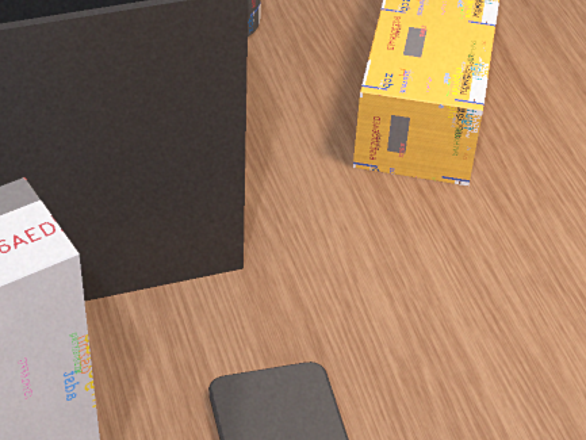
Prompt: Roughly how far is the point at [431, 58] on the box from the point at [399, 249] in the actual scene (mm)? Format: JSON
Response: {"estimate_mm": 137}

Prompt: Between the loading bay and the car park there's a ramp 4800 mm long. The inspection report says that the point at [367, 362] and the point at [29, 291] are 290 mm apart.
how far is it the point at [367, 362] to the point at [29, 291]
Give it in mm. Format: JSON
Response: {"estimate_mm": 290}

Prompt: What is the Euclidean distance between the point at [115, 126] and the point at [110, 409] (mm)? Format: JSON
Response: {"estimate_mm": 168}

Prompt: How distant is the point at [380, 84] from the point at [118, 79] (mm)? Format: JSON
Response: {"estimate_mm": 229}

